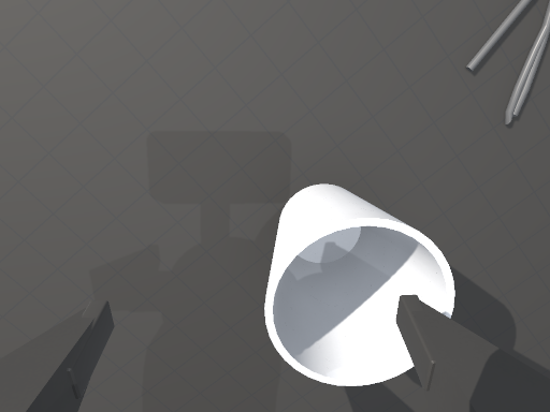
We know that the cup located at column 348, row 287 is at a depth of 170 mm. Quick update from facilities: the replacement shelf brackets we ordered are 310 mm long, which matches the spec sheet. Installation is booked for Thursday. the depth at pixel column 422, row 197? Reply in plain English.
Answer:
Depth: 186 mm.
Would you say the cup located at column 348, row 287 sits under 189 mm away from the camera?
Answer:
yes
